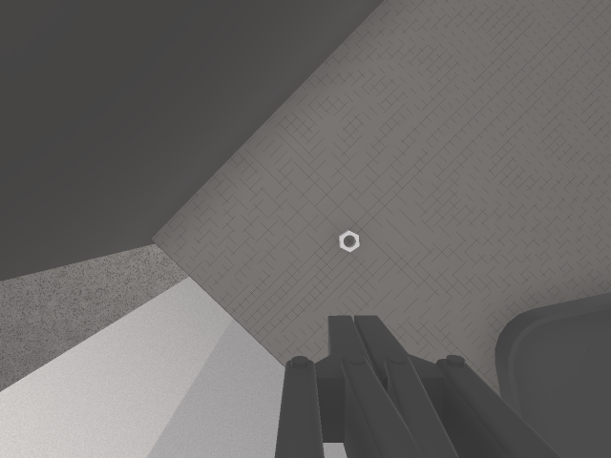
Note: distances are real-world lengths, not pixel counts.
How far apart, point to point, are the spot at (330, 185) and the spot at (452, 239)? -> About 141 mm, straight-line.
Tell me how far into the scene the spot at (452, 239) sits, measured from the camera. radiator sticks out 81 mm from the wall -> 365 mm, roughly.
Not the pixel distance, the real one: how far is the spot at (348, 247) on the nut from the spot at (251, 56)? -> About 202 mm, straight-line.
